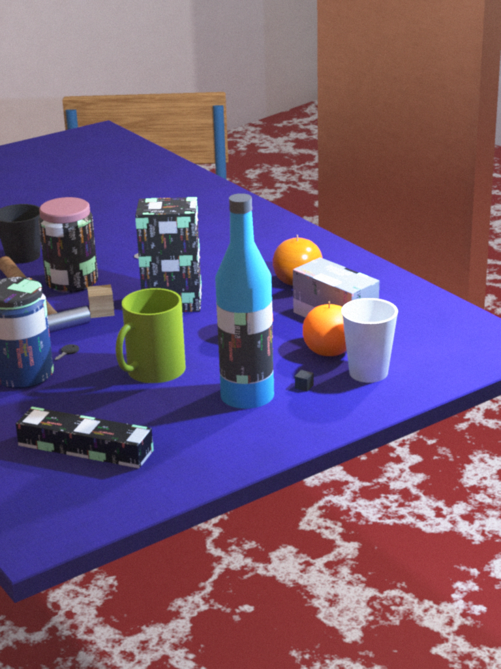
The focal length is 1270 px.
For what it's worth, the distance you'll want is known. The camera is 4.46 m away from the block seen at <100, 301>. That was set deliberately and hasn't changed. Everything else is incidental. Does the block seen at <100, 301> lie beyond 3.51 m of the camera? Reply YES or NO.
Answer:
YES.
